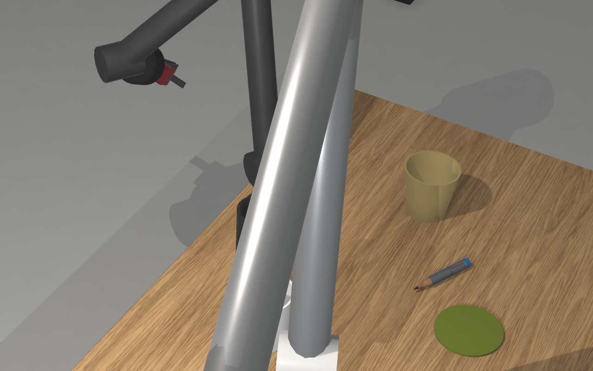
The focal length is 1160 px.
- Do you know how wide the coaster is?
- Approximately 0.3 ft.
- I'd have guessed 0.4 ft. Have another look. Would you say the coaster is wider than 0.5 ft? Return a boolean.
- False
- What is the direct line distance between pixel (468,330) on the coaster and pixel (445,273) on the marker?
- Approximately 0.4 ft.
